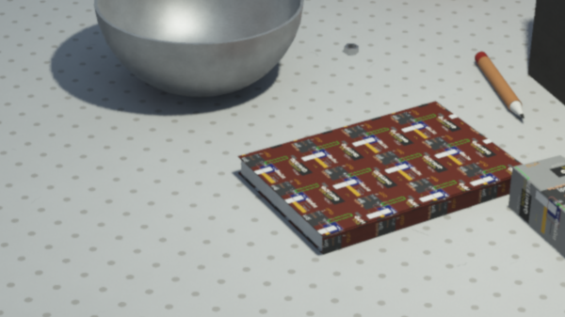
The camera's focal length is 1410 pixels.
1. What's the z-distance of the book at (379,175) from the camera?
About 115.8 centimeters.
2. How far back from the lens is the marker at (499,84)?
About 131.1 centimeters.
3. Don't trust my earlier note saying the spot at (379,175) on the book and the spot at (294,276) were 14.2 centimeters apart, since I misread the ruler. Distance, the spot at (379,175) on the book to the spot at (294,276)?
About 13.9 centimeters.
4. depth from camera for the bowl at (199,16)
About 139.2 centimeters.
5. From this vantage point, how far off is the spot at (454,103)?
About 130.1 centimeters.
